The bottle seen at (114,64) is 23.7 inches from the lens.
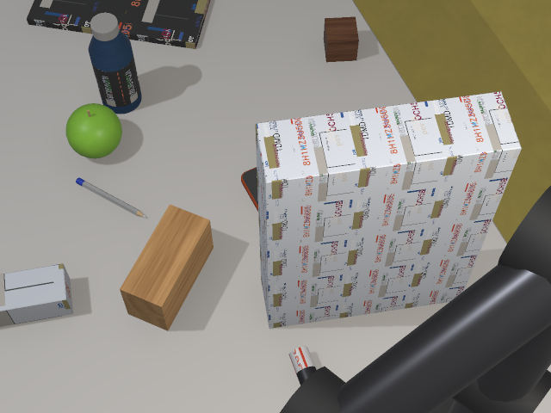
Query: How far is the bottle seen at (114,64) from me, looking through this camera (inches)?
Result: 23.7
